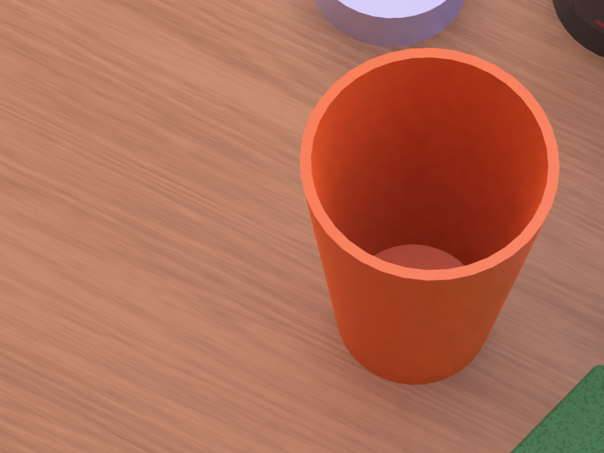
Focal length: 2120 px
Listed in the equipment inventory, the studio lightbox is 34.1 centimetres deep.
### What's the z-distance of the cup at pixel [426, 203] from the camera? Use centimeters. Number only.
65.2

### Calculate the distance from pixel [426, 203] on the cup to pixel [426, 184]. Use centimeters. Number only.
1.1

